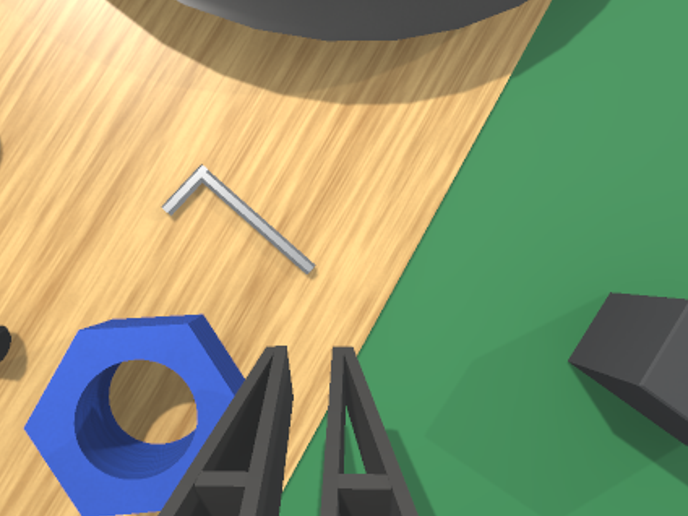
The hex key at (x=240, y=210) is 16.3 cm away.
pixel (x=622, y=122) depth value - 18.6 cm
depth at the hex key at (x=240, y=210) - 16.3 cm
